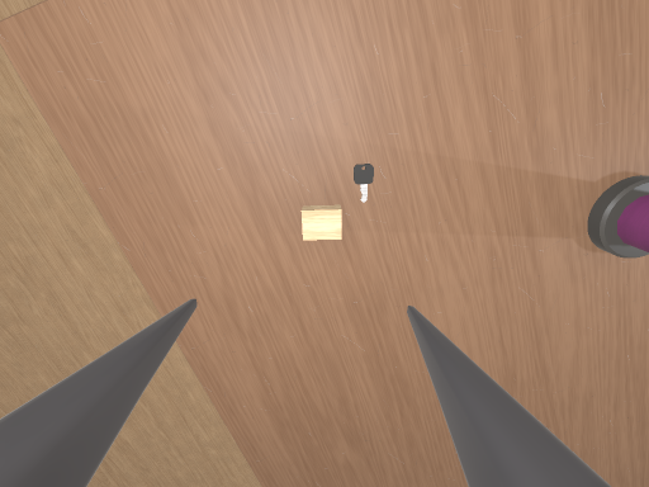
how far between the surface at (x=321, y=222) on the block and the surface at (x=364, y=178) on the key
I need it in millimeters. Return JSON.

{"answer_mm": 67}

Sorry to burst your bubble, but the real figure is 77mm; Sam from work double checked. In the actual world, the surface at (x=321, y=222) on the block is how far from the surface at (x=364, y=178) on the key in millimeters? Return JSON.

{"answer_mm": 77}

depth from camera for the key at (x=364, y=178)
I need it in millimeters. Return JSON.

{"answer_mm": 385}

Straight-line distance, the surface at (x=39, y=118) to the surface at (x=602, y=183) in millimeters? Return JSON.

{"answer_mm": 1674}

